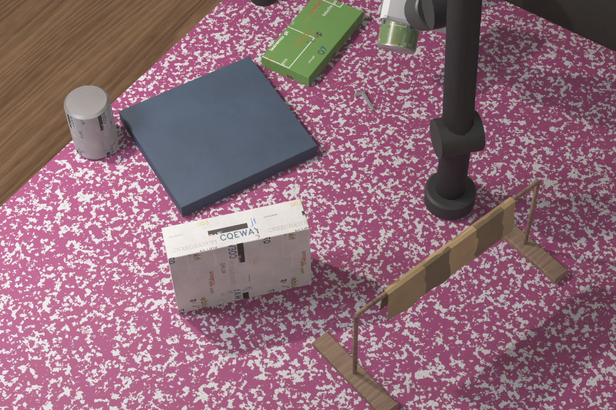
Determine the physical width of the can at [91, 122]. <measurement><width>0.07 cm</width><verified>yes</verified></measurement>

0.07 cm can't be right. It looks like about 0.07m.

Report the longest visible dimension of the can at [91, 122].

Around 0.12m long.

